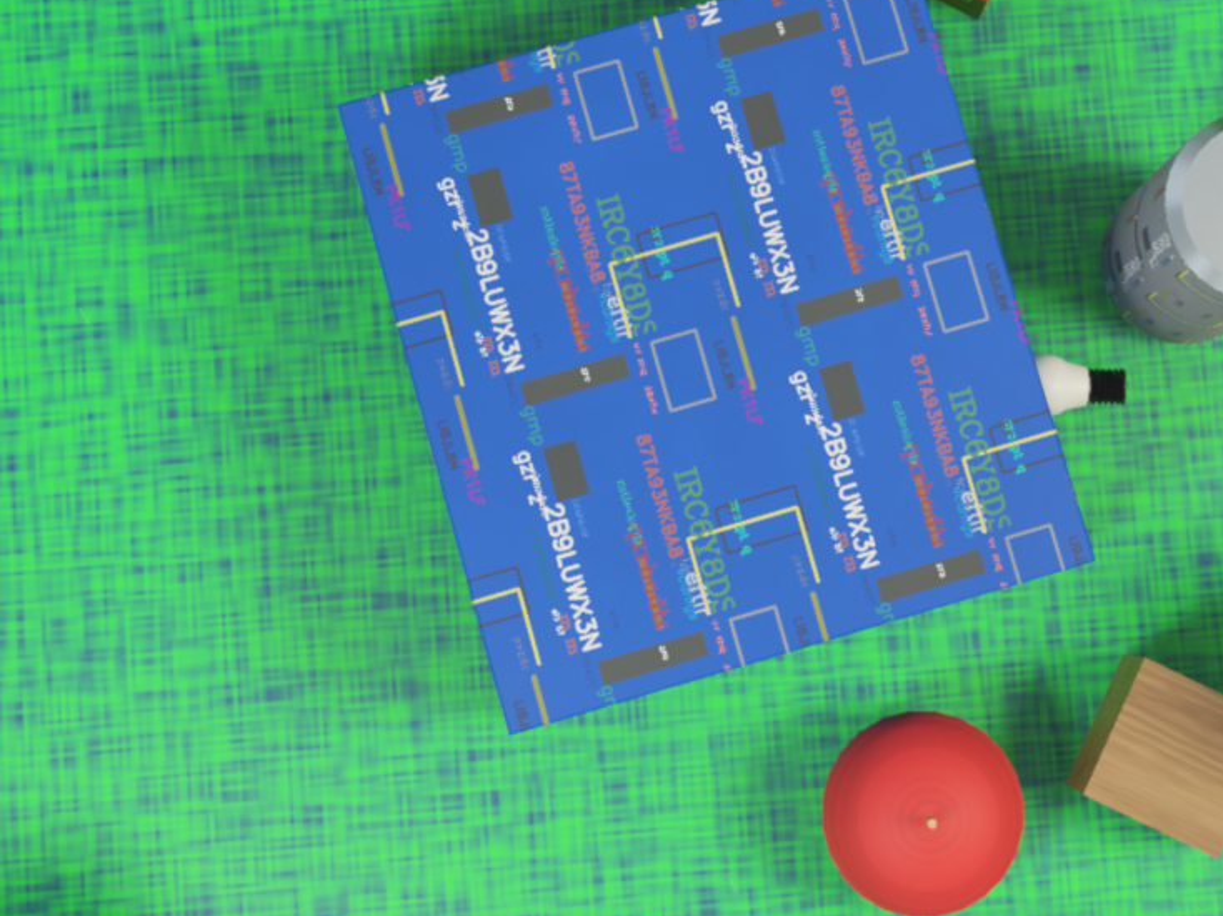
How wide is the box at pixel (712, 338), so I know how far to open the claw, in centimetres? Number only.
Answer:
17
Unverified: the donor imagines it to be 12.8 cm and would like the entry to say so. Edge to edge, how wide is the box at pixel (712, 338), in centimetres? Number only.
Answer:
17
